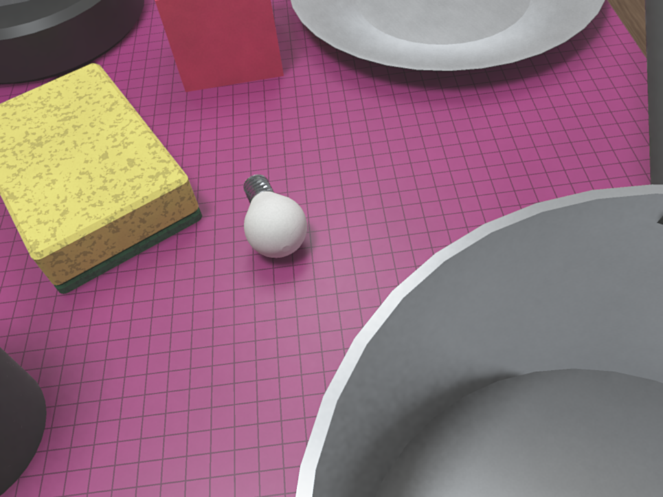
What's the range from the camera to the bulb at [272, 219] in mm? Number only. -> 250
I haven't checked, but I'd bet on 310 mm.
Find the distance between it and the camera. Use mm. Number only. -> 250
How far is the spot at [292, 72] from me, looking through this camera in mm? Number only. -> 347
